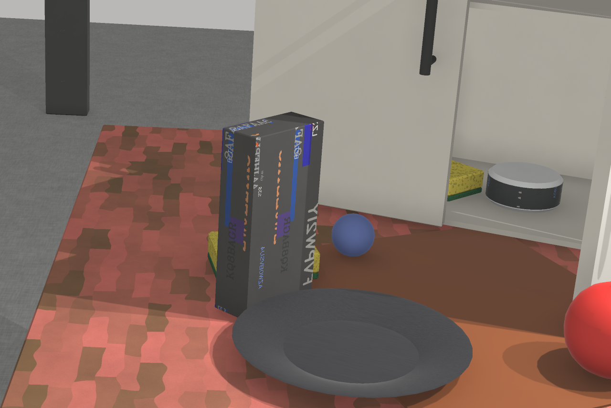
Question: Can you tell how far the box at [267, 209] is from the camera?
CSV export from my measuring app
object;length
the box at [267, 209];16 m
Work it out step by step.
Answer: 16 m can't be right, so I'll go by the picture.
Physical span: about 15.7 cm
Edges: (265, 298), (273, 116)
Span in pixels = sqrt((273 - 265)^2 + (298 - 116)^2) = 182 px
Focal length: about 1130 px
Depth = focal length * physical span / span in pixels = 1130 * 15.7 / 182 = 97.5 cm
